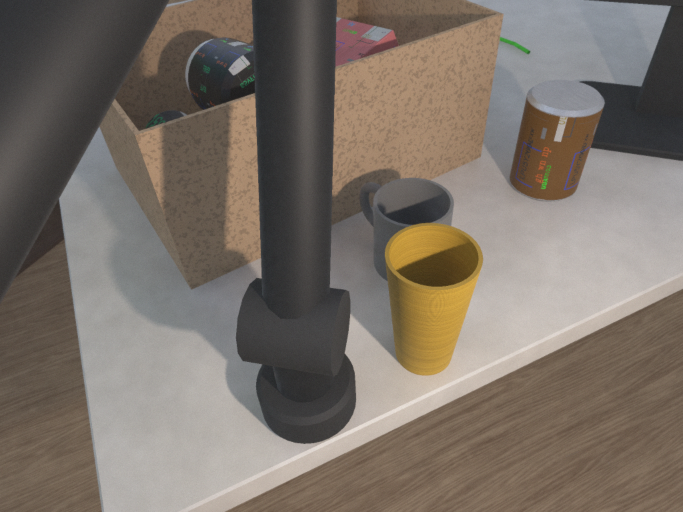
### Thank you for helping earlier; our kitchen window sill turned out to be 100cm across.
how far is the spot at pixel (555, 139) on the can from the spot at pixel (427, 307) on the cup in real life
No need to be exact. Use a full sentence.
The straight-line distance between the spot at pixel (427, 307) on the cup and the spot at pixel (555, 139) on the can is 27cm.

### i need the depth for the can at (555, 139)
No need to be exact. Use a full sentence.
The camera sees the can at (555, 139) at a depth of 52cm.

